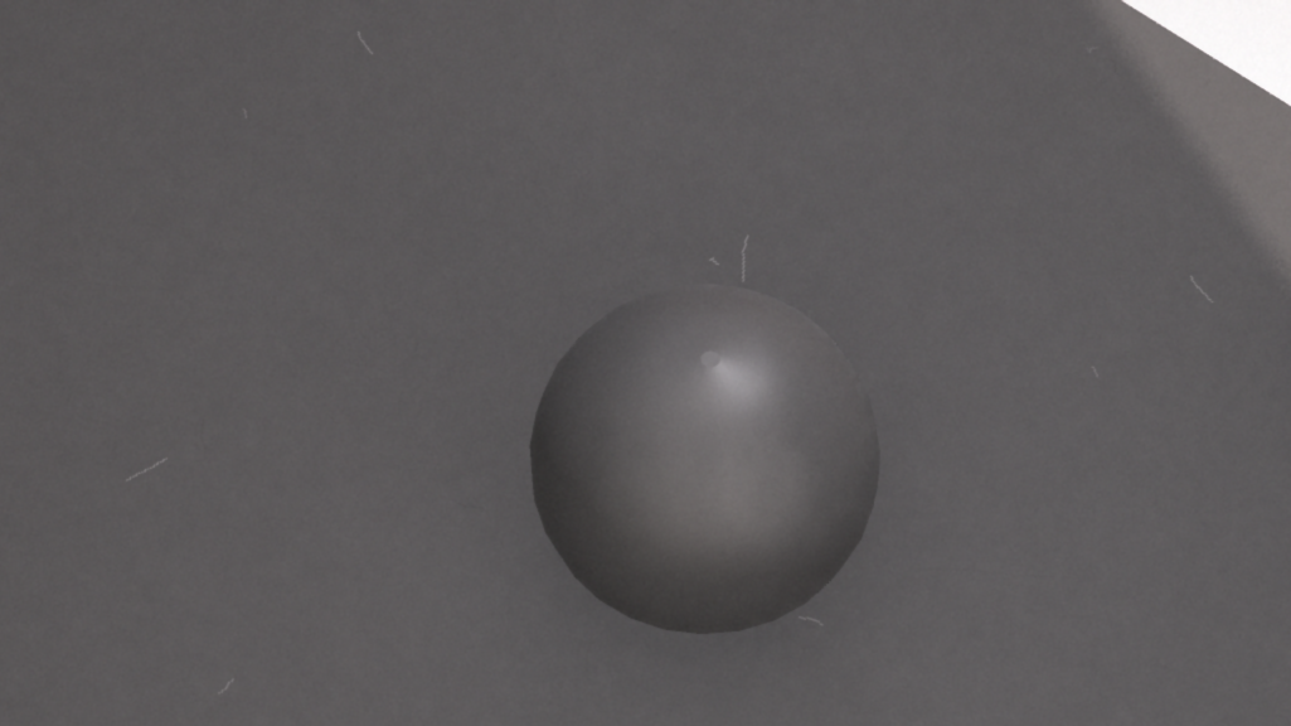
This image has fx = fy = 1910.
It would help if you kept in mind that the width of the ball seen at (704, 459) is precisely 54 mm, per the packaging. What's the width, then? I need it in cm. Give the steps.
Physical span ≈ 5.4 cm (from the question)
So the width is 5.4 cm.
